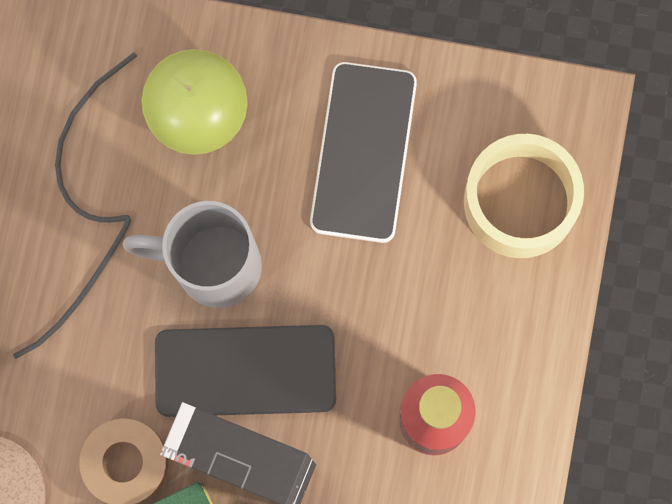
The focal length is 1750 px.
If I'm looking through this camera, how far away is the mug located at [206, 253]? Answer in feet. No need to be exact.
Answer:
5 ft
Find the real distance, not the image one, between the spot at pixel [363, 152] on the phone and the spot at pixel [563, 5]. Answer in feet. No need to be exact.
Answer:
3 ft
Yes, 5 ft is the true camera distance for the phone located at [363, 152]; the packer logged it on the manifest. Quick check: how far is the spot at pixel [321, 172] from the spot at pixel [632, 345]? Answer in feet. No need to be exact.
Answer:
3 ft
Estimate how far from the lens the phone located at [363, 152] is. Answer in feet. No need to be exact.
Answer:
5 ft
